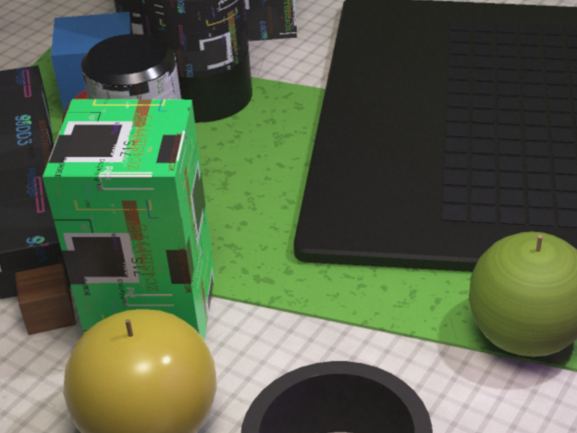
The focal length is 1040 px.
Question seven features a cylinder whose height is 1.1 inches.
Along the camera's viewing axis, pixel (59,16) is 36.6 inches out.
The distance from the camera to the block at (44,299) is 24.2 inches.
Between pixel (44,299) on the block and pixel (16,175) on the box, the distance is 4.3 inches.
